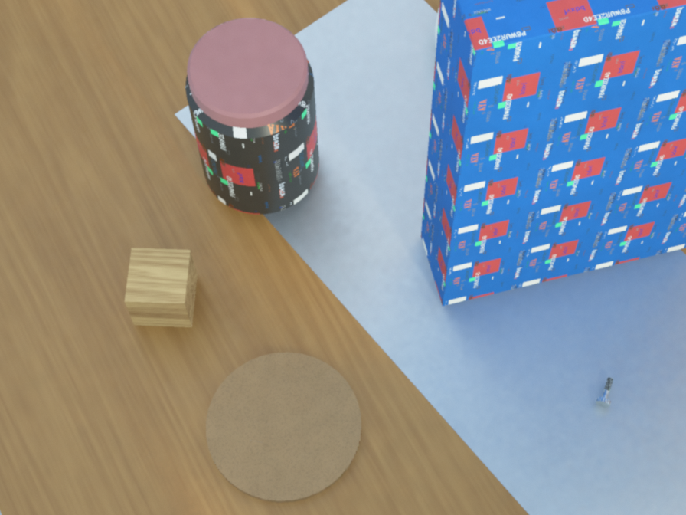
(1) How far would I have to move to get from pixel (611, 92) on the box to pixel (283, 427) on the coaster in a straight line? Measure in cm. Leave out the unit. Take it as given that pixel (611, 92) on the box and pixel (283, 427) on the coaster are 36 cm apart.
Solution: 36
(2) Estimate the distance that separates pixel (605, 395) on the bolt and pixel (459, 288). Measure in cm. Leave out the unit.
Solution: 13.6
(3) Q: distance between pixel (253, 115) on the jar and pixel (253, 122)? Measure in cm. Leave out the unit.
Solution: 0.7
